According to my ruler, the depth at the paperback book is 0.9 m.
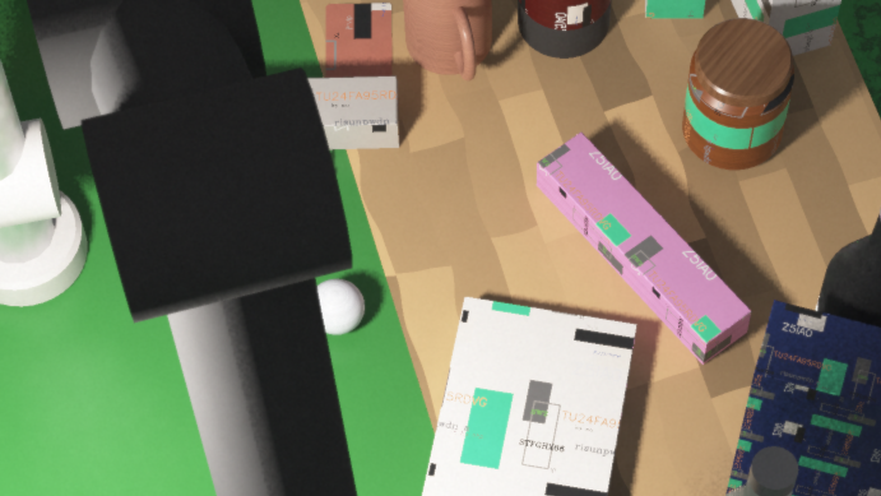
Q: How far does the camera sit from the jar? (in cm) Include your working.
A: Real span ~ 7.9 cm
Endpoints: (687, 84), (789, 104)
Span in the image = sqrt((789 - 687)**2 + (104 - 84)**2) = 104 px
Focal length ~ 2280 px
Depth = focal length * real span / span in the image = 2280 * 7.9 / 104 = 173.2 cm
